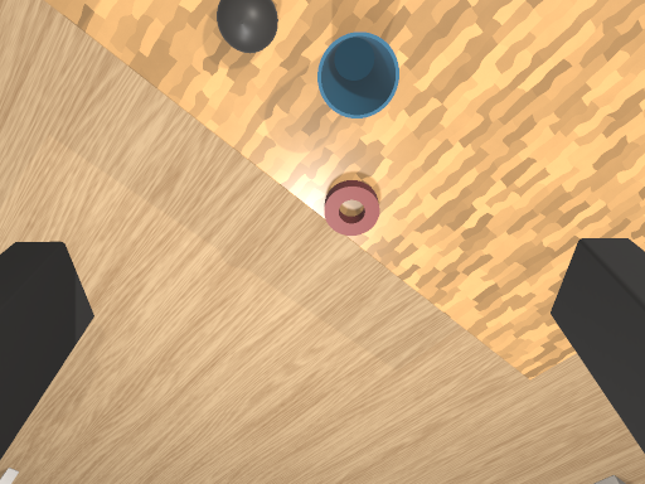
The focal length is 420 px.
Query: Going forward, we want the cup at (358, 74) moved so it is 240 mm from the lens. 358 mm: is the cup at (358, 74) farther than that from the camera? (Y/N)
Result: Y
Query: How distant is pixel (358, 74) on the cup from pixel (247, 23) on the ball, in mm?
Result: 125
